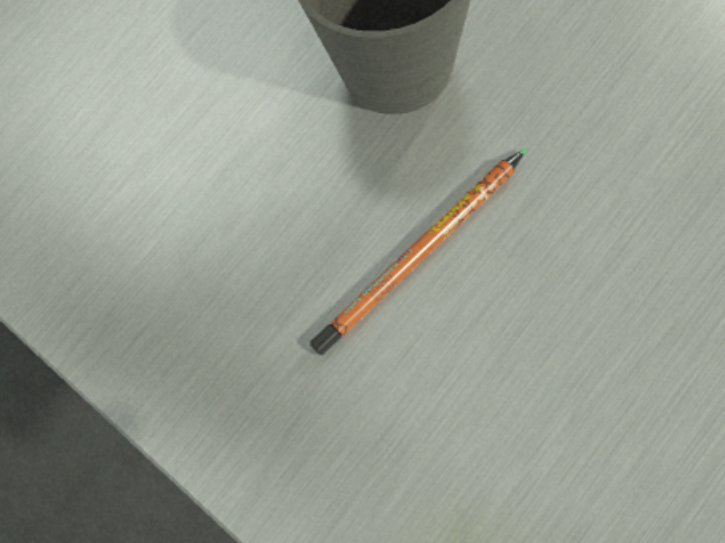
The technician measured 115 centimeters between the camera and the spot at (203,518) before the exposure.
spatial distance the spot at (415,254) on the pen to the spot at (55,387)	109 centimeters
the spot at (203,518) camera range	115 centimeters
